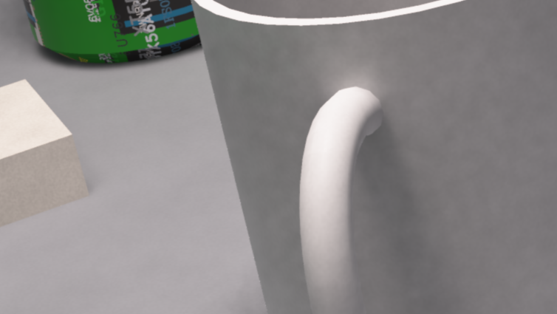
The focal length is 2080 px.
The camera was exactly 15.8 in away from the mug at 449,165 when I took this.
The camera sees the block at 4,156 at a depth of 22.4 in.
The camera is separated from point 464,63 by 15.5 in.
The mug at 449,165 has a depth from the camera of 15.8 in.
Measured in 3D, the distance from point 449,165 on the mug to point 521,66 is 0.9 in.
